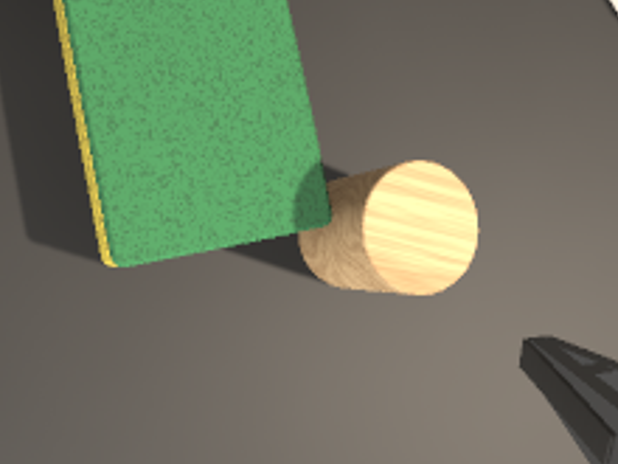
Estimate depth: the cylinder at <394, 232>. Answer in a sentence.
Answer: It's 20.7 centimetres away.
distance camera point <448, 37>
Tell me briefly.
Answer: Estimated at 27.1 centimetres.
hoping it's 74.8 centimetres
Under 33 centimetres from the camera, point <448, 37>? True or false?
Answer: true
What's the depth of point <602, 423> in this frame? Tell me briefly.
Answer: 10.3 centimetres or so.
